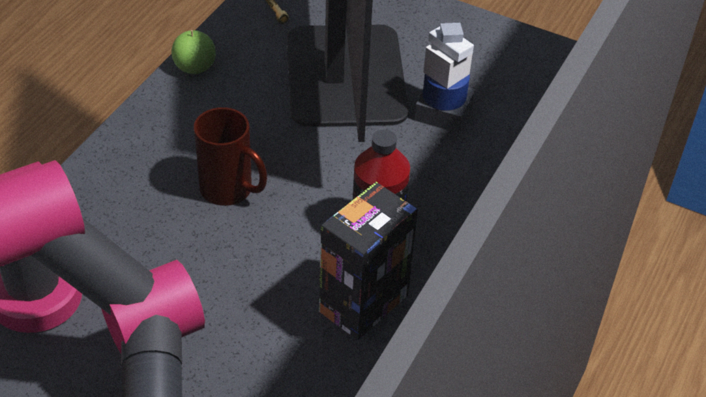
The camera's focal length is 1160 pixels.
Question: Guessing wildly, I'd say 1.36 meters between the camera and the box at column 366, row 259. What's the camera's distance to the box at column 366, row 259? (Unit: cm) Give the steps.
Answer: Real span ≈ 18.9 cm
Edge pixels: (355, 337), (373, 184)
Apparent span = √((373 − 355)² + (337 − 184)²) = 154 px
Depth = focal length × real span / apparent span = 1160 × 18.9 / 154 = 142.4 cm
